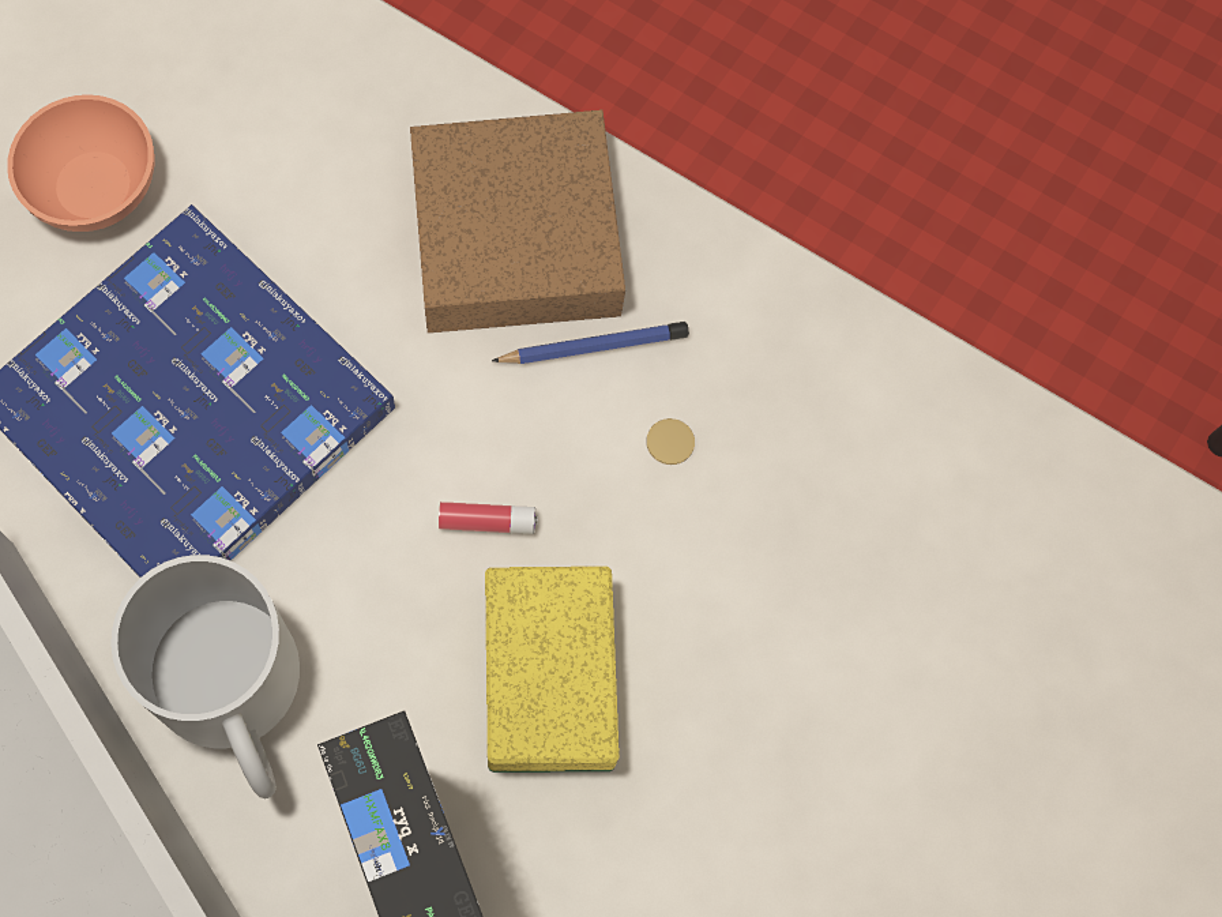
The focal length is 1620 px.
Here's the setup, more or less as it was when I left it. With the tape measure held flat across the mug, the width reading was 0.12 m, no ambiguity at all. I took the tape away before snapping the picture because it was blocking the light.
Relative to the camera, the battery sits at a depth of 0.998 m.
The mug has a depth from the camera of 0.989 m.
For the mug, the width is 0.12 m.
